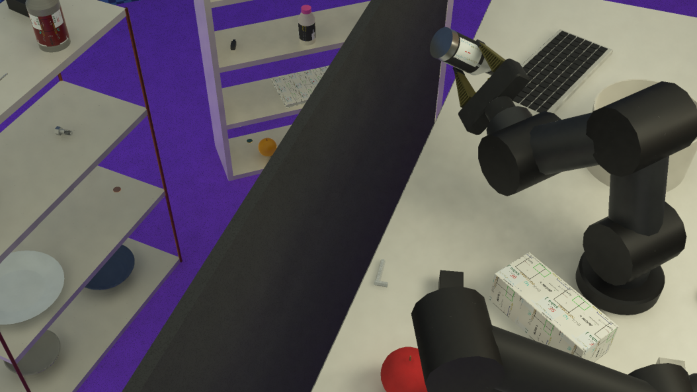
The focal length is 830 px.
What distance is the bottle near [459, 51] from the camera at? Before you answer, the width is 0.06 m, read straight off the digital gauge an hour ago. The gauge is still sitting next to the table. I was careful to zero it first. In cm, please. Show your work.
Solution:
Actual size = 6.0 cm, as given
Edges: (457, 67), (470, 39)
Size in the image = √((470 − 457)² + (67 − 39)²) = 31 px
Depth = focal length × actual size ÷ size in the image = 830 × 6.0 ÷ 31 = 160.6 cm
